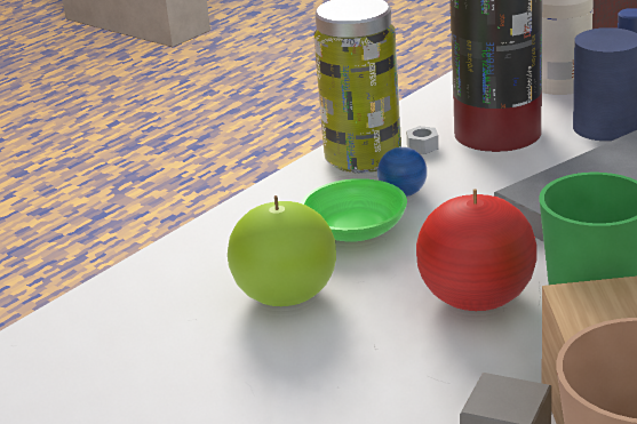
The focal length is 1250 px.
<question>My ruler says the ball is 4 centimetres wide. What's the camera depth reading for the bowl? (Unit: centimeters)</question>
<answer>That's 101.4 cm.</answer>
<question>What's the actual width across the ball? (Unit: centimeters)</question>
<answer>From what you told me, 4 cm.</answer>
